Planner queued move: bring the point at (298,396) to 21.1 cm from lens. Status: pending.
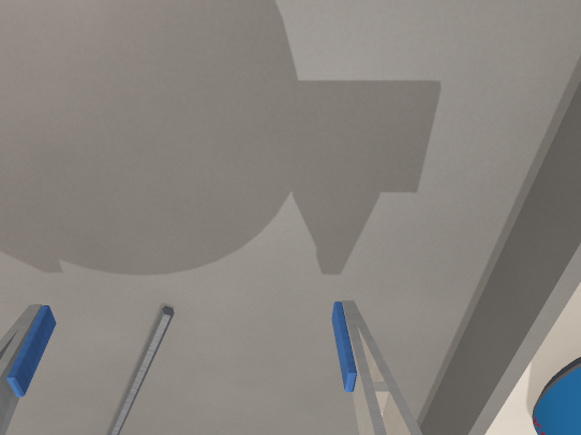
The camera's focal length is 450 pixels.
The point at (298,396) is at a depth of 15.1 cm.
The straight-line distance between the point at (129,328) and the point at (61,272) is 2.6 cm.
